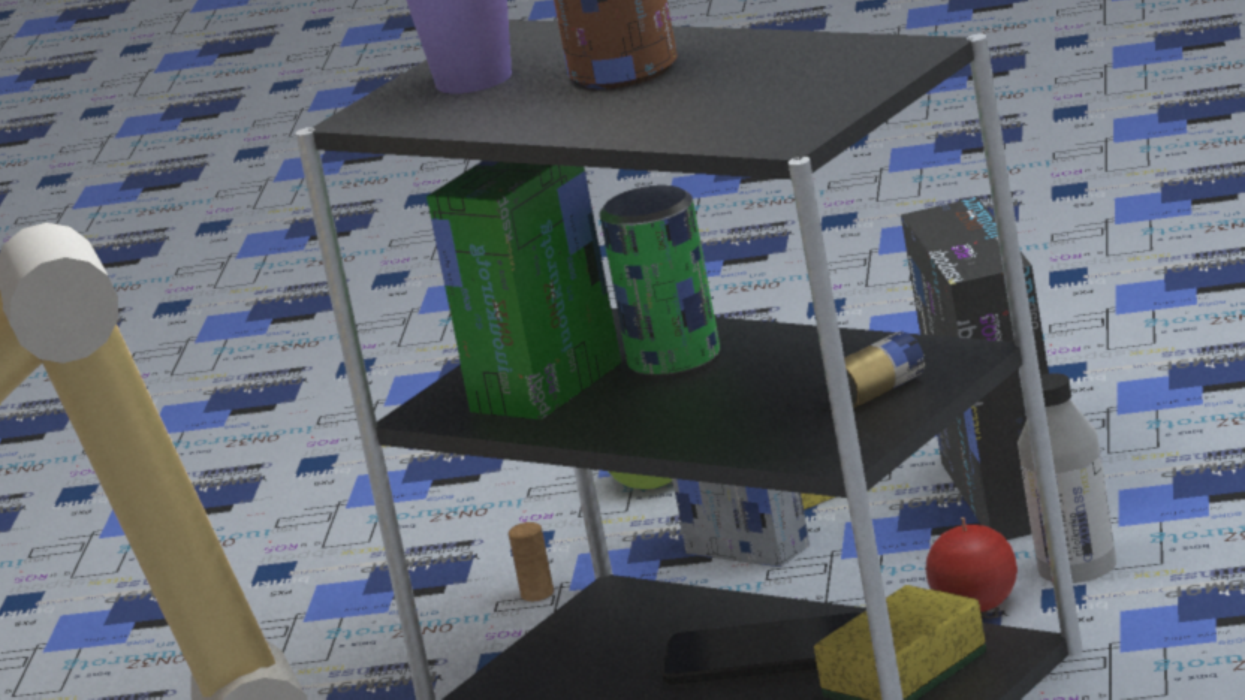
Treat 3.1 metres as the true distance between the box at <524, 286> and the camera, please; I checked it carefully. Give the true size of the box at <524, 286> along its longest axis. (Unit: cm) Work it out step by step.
Distance = 310.0 cm (as stated)
Edges: (501, 161), (552, 410)
Span in the image = sqrt((552 - 501)**2 + (410 - 161)**2) = 254 px
Focal length ~ 4430 px
True span = distance * span in the image / focal length = 310.0 * 254 / 4430 = 17.8 cm
